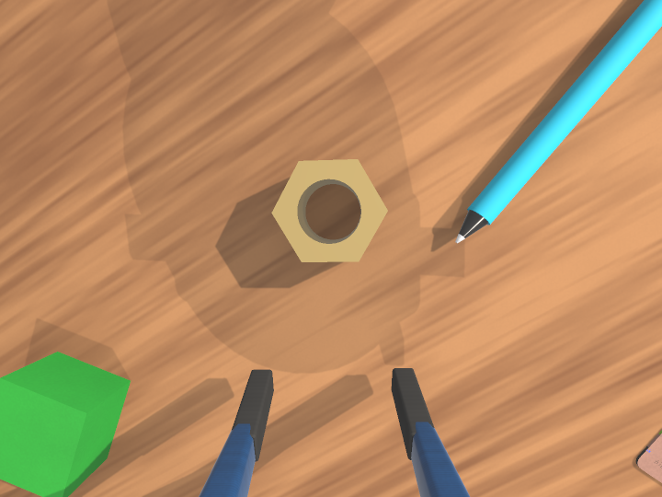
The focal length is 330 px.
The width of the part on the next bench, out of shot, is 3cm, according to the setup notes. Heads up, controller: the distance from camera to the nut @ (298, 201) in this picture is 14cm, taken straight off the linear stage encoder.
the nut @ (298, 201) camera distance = 14cm.
